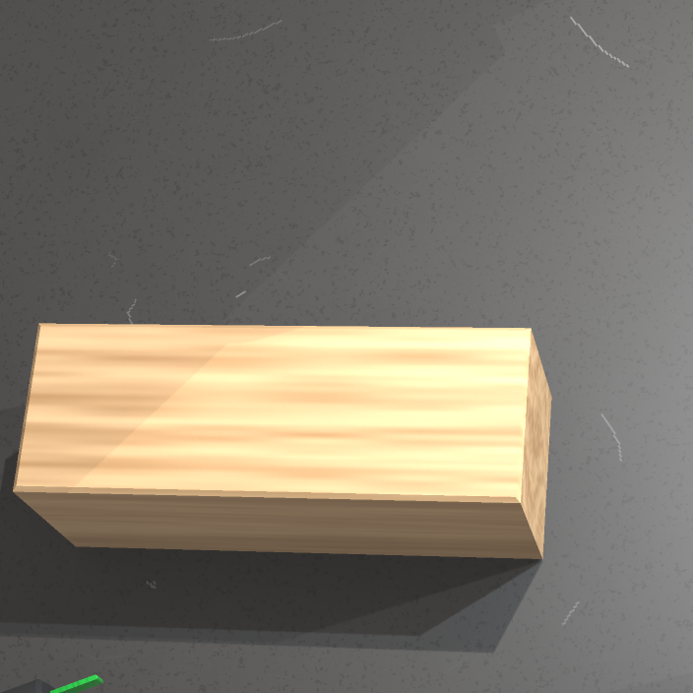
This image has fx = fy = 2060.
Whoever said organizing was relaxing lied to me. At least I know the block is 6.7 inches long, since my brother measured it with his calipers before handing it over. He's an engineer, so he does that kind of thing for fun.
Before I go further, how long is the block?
6.7 inches.

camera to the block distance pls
25.2 inches.

